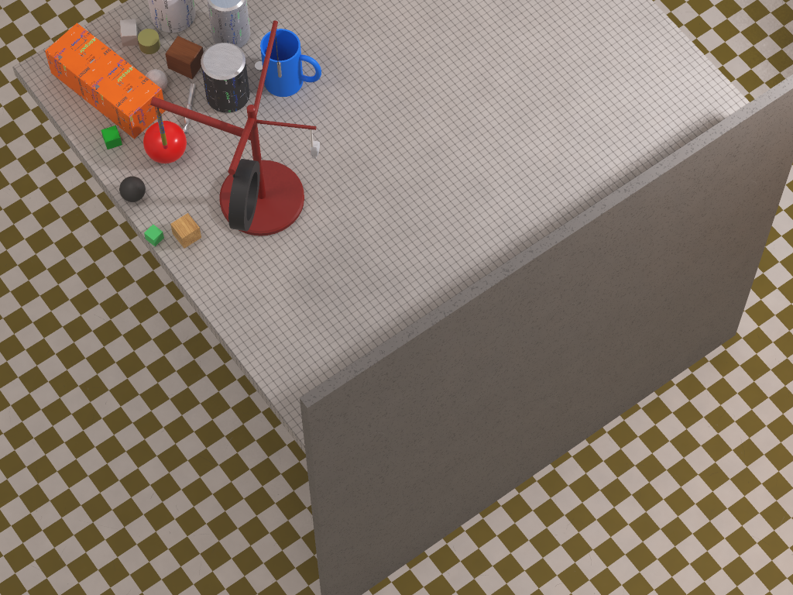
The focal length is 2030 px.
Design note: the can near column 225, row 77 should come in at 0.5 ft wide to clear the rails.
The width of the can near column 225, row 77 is 0.2 ft.
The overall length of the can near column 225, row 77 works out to 0.4 ft.
